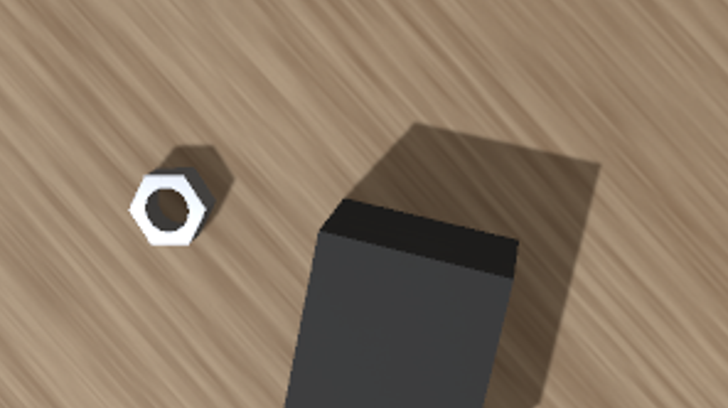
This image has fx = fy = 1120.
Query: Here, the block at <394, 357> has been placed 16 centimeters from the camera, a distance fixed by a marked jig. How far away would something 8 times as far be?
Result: 128 centimeters
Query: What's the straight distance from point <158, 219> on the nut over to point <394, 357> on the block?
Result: roughly 4.6 centimeters
